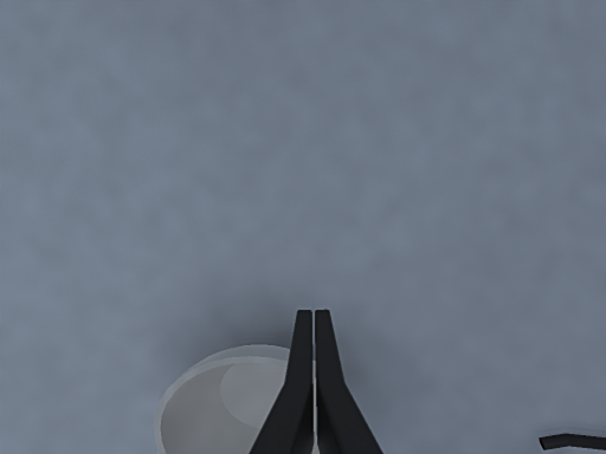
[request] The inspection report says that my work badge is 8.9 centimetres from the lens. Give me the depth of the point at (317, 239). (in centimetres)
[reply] Roughly 16.1 centimetres.
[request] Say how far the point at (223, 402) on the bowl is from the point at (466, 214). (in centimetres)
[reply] Roughly 14.3 centimetres.
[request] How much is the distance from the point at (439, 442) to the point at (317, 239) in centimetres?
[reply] Roughly 13 centimetres.
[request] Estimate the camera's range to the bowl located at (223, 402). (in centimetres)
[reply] Roughly 19.2 centimetres.
